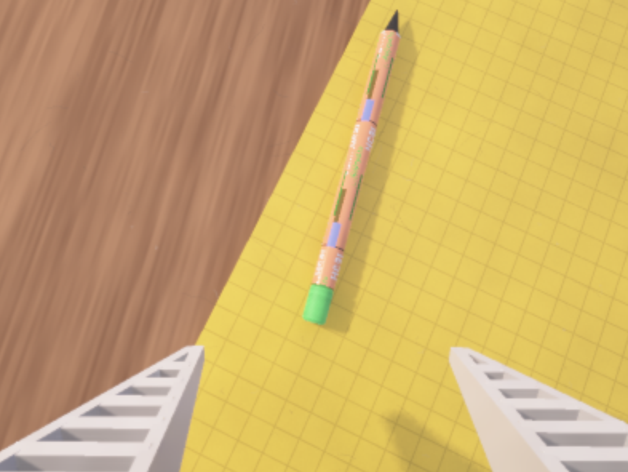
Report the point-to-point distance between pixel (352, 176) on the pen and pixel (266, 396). approx. 9.5 cm
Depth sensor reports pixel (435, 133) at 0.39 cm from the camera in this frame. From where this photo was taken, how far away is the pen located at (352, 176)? approx. 18.9 cm
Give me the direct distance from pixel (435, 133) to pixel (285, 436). approx. 14.4 cm
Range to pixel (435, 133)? Roughly 20.7 cm. The 0.39 cm figure must have the wrong number or unit.
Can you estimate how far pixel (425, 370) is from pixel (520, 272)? approx. 5.8 cm
